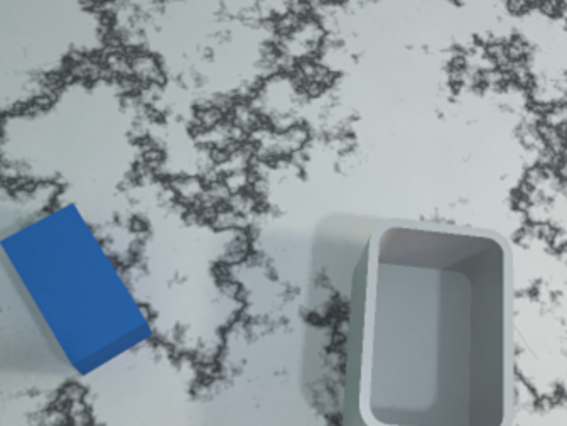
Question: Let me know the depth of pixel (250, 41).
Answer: 55.2 cm

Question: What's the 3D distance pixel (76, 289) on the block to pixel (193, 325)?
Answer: 7.2 cm

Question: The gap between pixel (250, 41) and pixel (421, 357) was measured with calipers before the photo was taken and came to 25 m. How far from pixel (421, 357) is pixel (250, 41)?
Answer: I think there's been a mix-up: it looks like 24.6 cm, not 25 m.

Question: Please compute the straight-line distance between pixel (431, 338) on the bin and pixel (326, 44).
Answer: 21.9 cm

